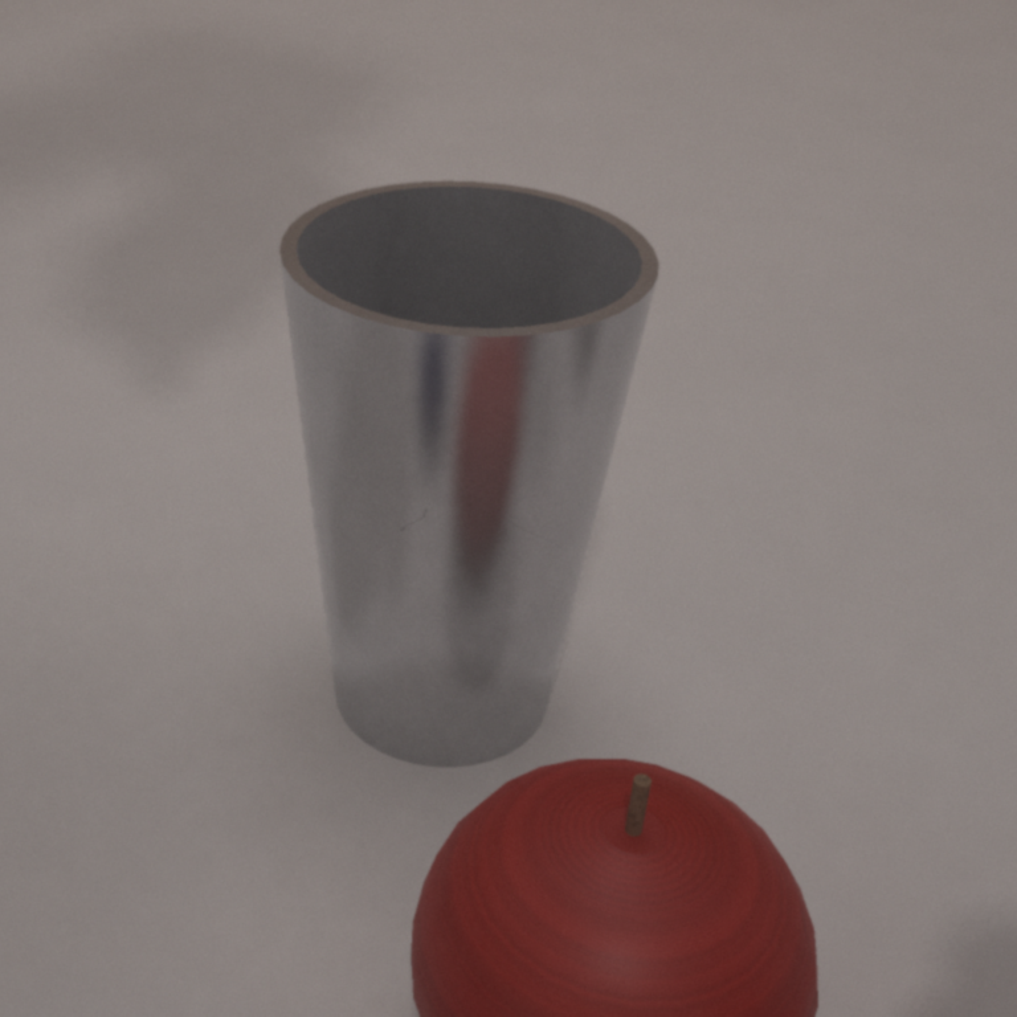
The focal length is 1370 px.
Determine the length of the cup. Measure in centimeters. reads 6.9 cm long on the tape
6.9 cm
